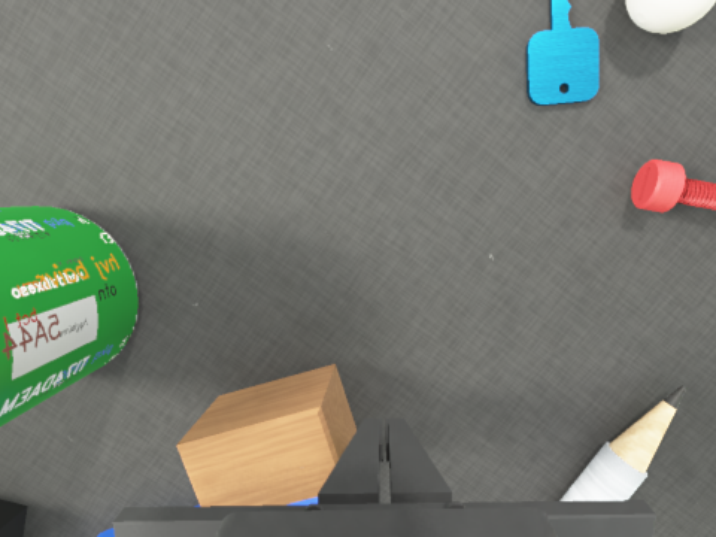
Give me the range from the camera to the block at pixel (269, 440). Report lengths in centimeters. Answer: 16.1
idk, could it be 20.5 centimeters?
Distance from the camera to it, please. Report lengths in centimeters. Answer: 16.1
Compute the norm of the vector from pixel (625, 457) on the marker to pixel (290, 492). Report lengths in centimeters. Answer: 13.7
